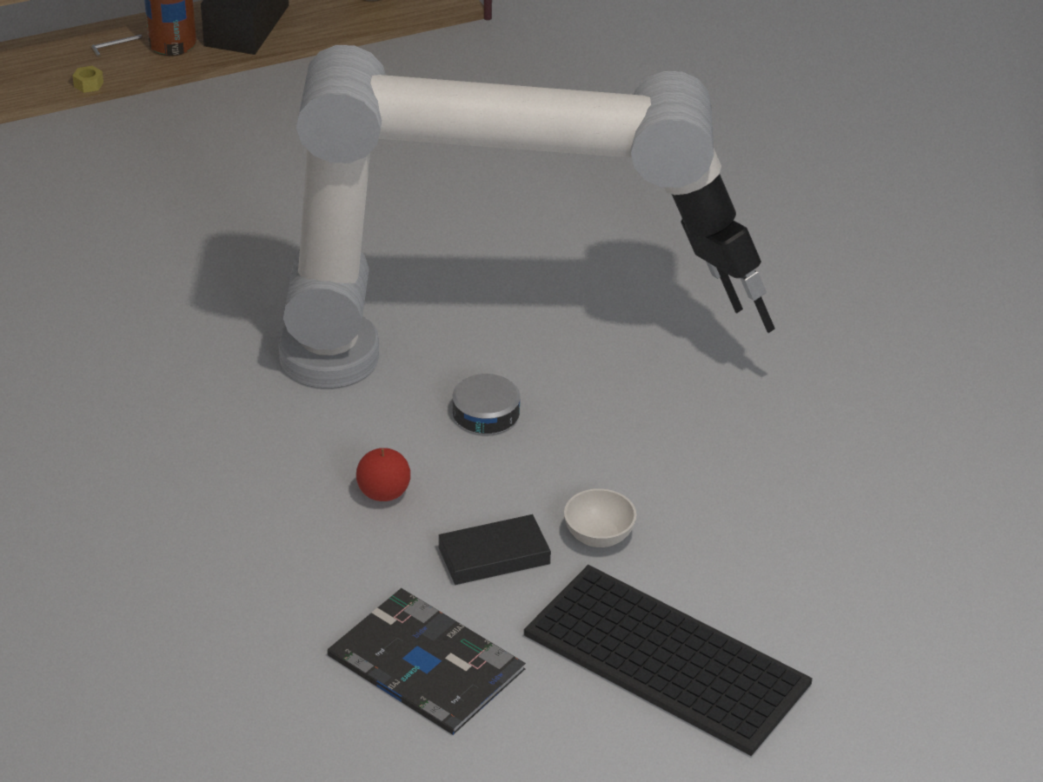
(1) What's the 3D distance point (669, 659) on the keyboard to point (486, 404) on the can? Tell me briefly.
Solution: They're about 0.46 metres apart.
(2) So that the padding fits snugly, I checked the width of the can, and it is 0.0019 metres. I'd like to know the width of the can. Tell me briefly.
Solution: I think there's been a mix-up: it looks like 0.08 metres, not 0.0019 metres.
